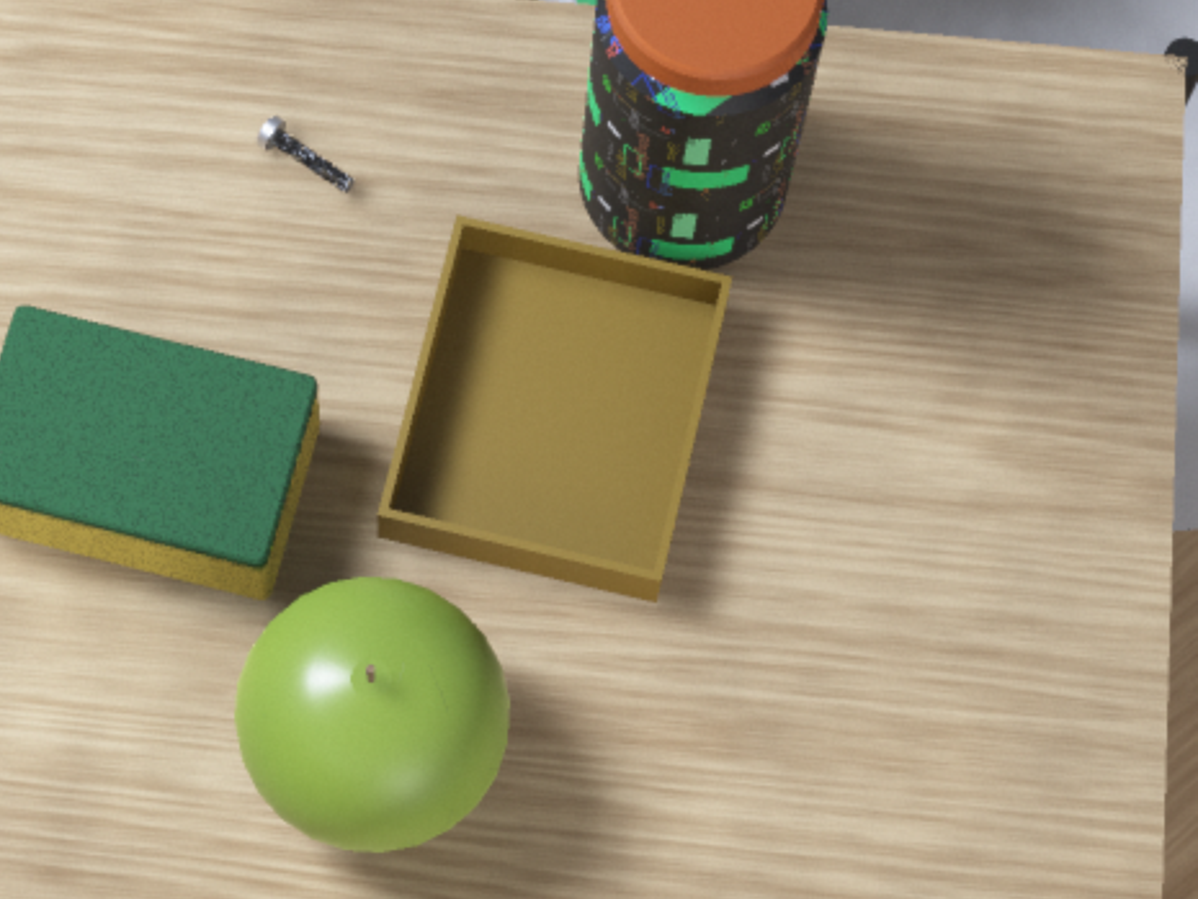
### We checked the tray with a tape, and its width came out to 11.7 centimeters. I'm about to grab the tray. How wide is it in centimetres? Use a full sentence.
Edge to edge, the tray spans 11.7 centimeters.

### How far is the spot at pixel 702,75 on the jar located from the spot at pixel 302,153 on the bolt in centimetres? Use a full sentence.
Going straight from the spot at pixel 702,75 on the jar to the spot at pixel 302,153 on the bolt covers 23.6 centimeters.

